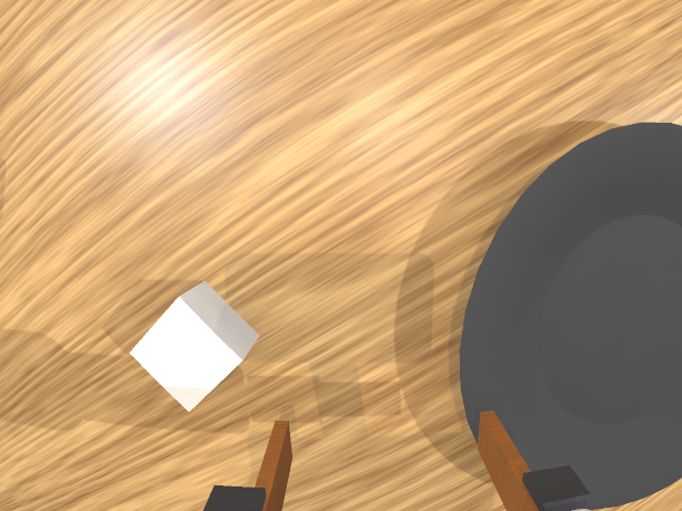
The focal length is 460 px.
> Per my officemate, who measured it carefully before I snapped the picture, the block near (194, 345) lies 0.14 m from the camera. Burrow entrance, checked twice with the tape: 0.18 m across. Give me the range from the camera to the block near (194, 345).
0.14 m
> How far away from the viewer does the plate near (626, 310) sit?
~0.153 m
